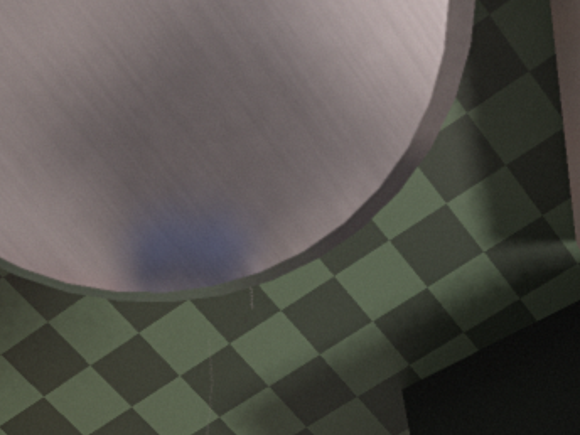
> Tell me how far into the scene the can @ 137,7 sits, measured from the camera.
about 12.2 centimeters
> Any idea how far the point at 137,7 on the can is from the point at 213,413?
about 9.4 centimeters
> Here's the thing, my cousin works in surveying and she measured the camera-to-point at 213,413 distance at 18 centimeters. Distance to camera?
18 centimeters
